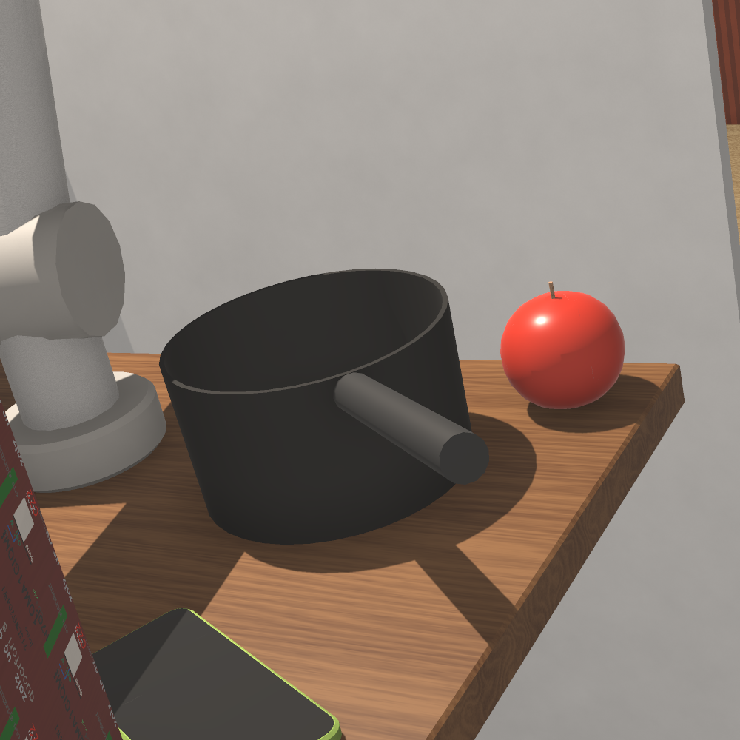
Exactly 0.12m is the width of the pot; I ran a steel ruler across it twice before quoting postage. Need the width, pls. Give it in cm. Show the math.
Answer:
Actual span = 12.0 cm (your figure)
No estimate is needed, so the answer is 12.0 cm.
